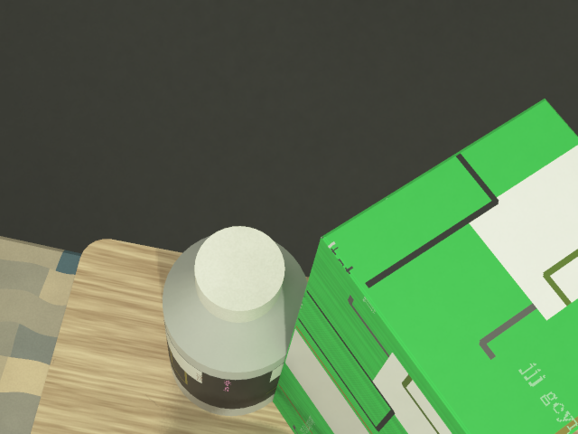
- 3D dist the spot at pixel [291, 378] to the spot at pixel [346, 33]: 990 mm
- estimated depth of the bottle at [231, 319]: 319 mm
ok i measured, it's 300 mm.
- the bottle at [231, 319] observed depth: 300 mm
